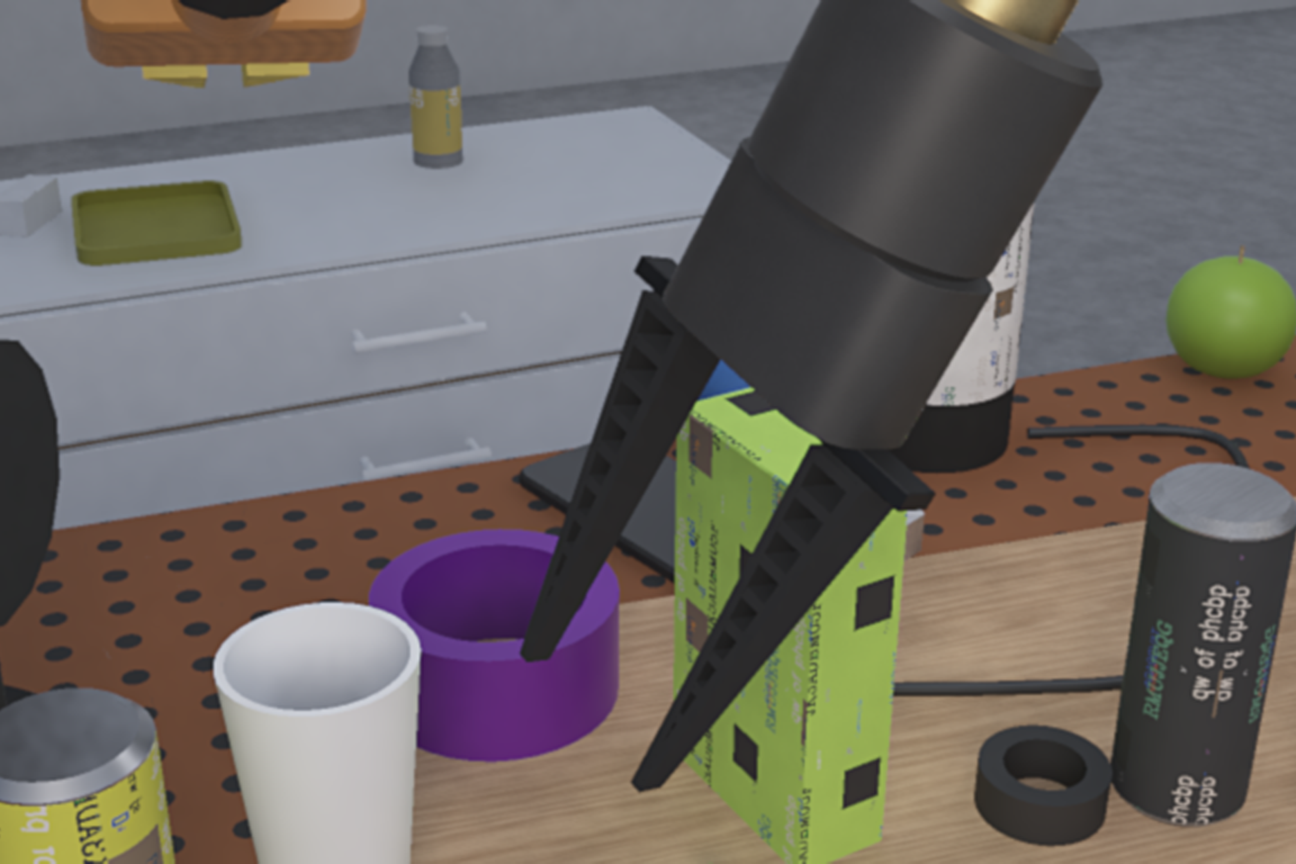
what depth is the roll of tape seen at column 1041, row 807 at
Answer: Around 68.4 centimetres.
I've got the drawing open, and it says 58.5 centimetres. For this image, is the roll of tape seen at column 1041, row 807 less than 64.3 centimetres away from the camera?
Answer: Yes
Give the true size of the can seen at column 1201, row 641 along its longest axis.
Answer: It's 12 centimetres long.
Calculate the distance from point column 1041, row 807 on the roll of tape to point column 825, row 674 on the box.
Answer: It comes to 9.4 centimetres.
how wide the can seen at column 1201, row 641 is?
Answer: 4.4 centimetres wide.
